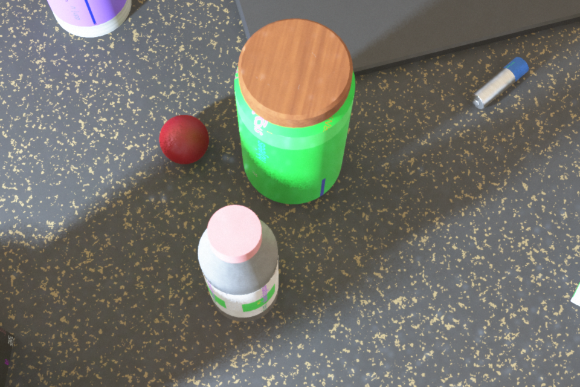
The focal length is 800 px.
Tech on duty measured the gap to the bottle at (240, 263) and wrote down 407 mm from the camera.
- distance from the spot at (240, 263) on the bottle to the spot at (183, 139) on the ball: 130 mm.
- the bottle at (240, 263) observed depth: 407 mm.
